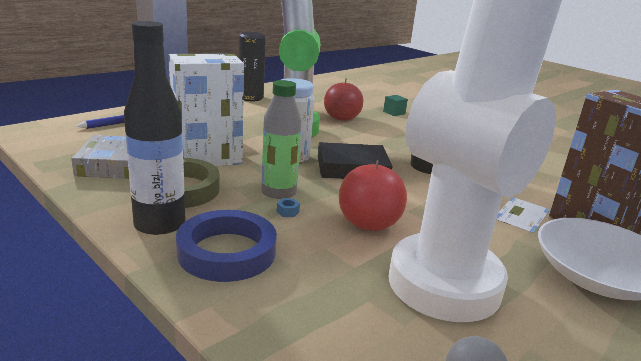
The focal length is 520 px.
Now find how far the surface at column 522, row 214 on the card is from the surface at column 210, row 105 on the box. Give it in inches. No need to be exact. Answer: 18
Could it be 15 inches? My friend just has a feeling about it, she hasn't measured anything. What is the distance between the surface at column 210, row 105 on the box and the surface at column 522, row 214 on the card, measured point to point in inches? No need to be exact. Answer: 18
